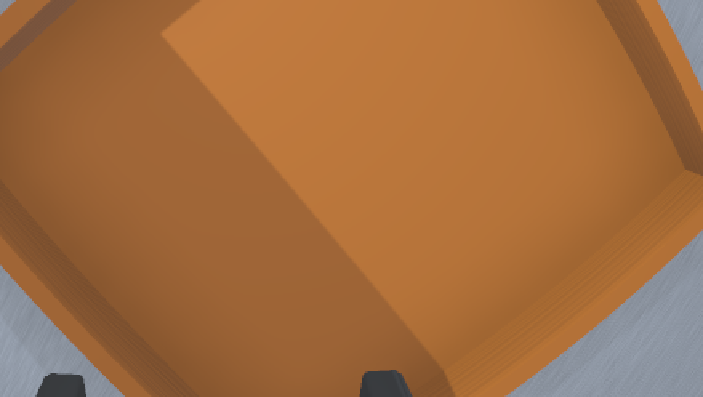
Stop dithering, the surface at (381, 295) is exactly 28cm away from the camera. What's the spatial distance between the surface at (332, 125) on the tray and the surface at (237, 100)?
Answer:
Approximately 4cm.
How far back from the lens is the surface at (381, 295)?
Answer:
28cm.
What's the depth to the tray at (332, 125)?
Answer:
Approximately 25.5cm.
